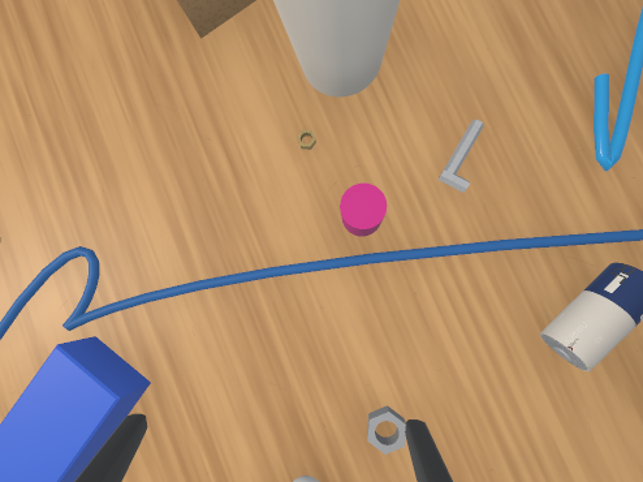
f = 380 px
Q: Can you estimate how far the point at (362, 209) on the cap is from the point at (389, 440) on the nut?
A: ~0.124 meters
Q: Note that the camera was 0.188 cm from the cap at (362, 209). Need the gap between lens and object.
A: 0.188 cm can't be right. It looks like about 0.188 meters.
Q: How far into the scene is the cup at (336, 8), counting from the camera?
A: ~0.144 meters
